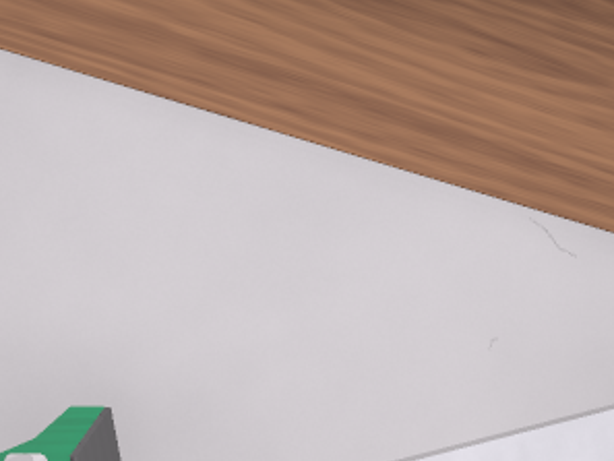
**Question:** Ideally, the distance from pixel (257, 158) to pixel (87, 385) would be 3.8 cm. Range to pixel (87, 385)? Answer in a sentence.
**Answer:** Pixel (87, 385) has a depth from the camera of 14.9 cm.

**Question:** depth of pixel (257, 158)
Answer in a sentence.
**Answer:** Along the camera's viewing axis, pixel (257, 158) is 15.2 cm out.

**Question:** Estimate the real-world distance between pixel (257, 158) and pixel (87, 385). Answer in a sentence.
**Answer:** From pixel (257, 158) to pixel (87, 385) it is 6.5 cm.

